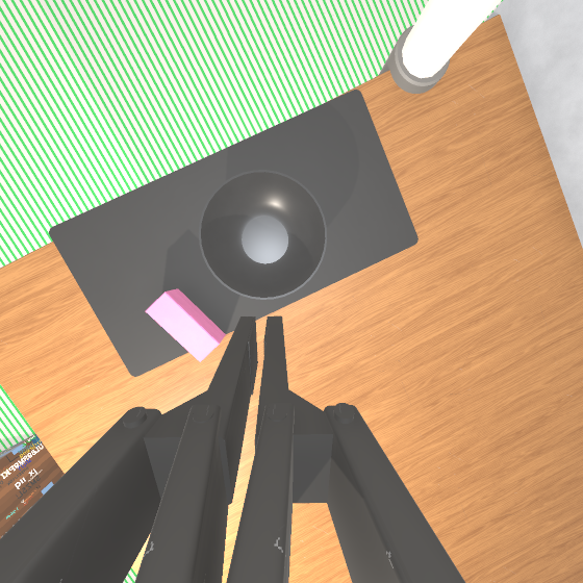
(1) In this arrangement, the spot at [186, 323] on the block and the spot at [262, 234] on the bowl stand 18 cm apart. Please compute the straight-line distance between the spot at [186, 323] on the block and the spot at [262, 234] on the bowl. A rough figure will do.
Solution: 18 cm.
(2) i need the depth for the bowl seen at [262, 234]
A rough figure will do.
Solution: 41 cm.
